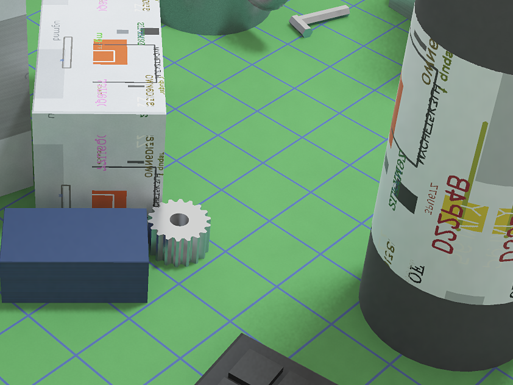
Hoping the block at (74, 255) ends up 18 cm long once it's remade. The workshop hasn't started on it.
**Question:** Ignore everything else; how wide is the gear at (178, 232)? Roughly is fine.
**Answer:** 3 cm

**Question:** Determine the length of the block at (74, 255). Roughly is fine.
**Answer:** 6 cm

